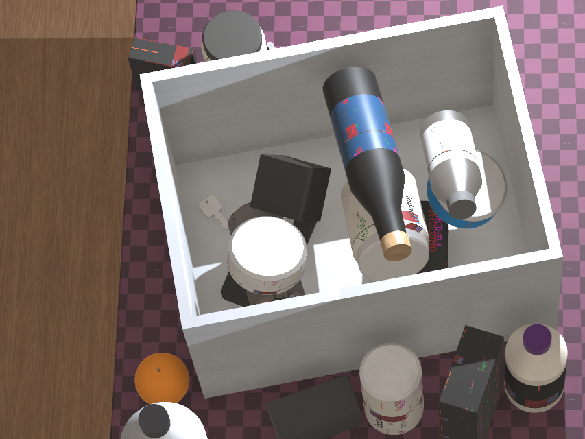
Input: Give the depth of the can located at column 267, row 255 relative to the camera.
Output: About 2.57 meters.
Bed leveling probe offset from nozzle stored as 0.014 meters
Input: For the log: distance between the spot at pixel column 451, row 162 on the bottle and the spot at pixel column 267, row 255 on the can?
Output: About 0.22 meters.
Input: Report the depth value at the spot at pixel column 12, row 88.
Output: About 3.62 meters.
